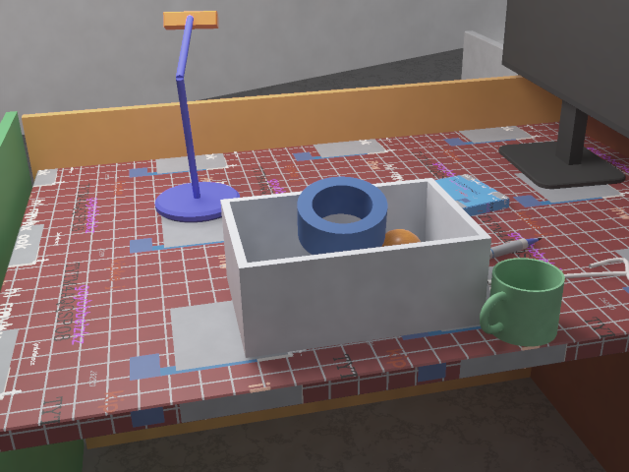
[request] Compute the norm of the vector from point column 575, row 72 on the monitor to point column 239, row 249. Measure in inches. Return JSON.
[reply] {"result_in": 30.5}
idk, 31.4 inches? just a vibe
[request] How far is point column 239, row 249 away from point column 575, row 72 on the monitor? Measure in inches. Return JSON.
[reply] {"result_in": 30.5}
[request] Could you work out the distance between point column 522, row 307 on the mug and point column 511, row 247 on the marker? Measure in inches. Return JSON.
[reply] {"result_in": 9.5}
